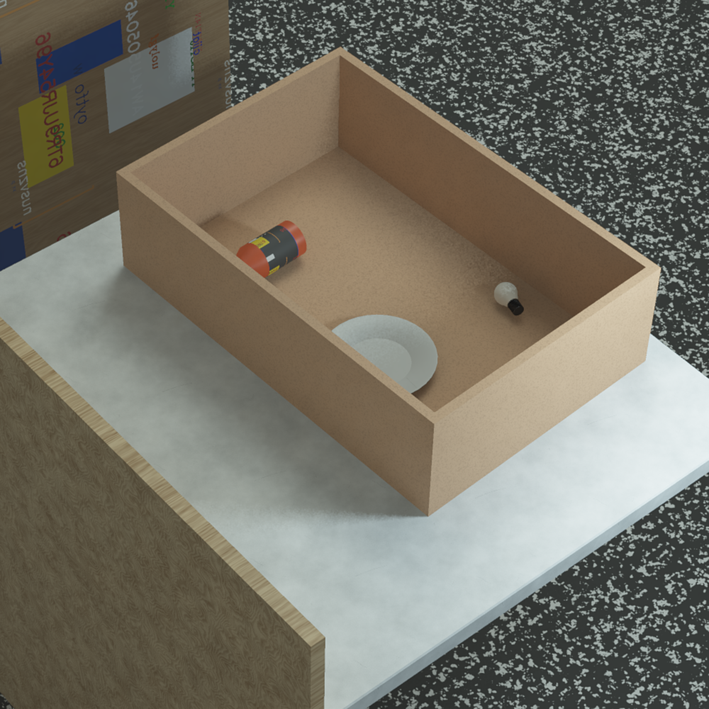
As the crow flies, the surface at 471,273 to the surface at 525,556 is 0.49 m.
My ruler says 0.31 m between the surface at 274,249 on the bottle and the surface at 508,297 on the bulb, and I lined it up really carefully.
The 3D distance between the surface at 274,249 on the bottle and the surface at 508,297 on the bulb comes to 0.31 m.
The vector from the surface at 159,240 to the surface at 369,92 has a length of 0.37 m.
